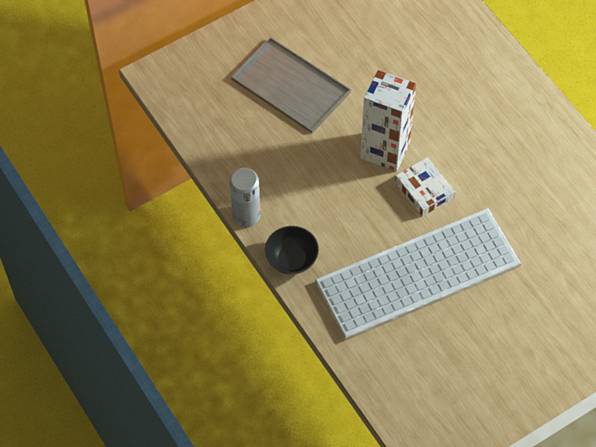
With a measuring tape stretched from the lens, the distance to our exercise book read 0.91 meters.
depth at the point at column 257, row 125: 3.07 meters
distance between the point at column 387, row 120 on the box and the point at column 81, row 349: 0.71 meters
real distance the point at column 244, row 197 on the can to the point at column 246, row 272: 0.82 meters
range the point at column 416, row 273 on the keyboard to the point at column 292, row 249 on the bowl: 0.24 meters
